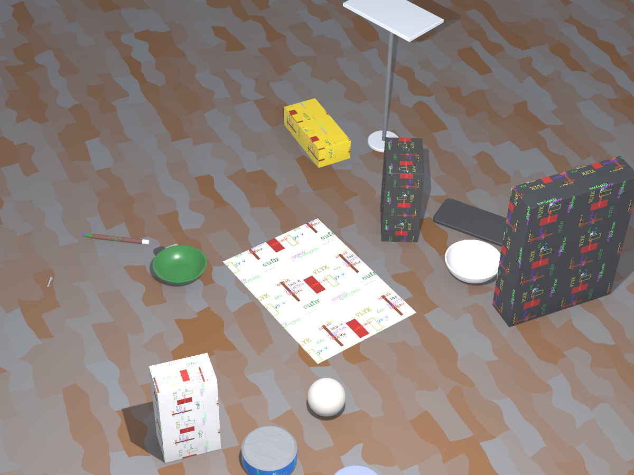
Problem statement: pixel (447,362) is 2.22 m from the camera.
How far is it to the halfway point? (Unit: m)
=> That would be 1.11 m.
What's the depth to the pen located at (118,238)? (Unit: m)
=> 2.44 m.
